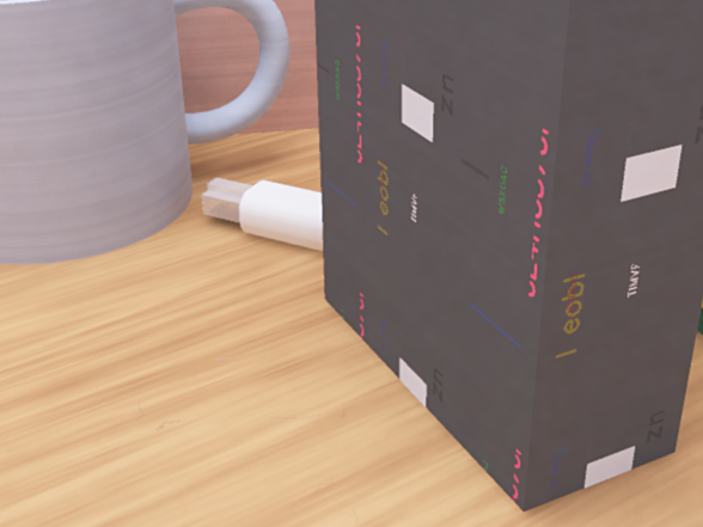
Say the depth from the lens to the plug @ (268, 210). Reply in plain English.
I'd say 12 inches.
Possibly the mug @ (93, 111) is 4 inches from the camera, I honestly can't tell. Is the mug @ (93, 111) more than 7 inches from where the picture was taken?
yep
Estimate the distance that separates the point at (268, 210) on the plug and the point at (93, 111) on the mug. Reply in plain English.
2 inches
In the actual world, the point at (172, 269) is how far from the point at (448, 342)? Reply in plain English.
I get 4 inches.
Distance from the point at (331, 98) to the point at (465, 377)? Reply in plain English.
Straight line: 3 inches.
